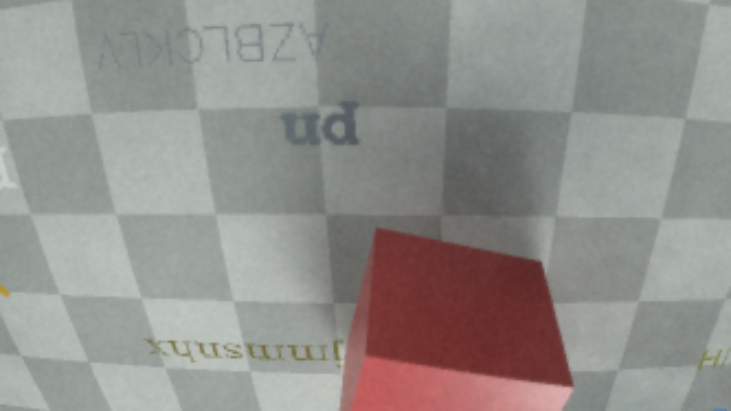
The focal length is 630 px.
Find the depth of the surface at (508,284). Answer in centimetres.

14.8

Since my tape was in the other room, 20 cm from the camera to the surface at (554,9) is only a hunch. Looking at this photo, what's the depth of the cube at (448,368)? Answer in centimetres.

12.1

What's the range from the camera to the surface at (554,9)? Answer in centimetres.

12.4

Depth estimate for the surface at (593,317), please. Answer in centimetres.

16.8

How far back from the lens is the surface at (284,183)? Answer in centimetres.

15.2

